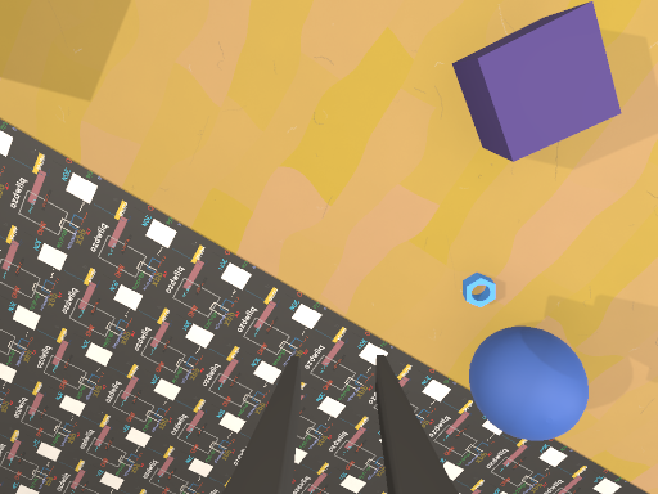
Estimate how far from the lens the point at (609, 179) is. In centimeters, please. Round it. 27
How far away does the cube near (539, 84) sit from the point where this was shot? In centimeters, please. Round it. 21
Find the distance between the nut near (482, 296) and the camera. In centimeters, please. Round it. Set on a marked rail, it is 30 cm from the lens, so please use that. 30
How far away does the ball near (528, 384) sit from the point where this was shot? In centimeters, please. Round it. 25
